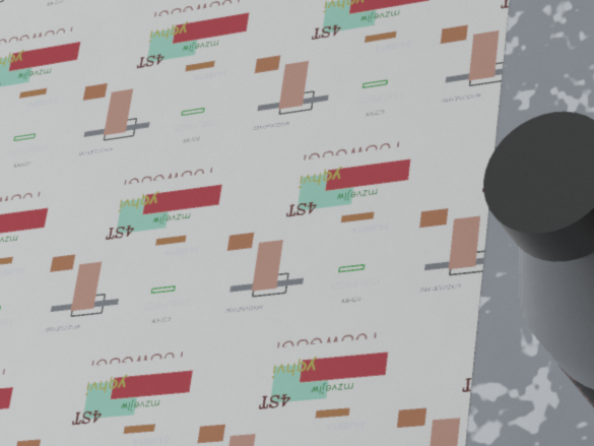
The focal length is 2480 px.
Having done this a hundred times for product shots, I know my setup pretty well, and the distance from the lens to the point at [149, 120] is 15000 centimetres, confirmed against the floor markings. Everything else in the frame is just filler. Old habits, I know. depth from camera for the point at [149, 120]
15000 centimetres can't be right. It looks like about 80.1 centimetres.
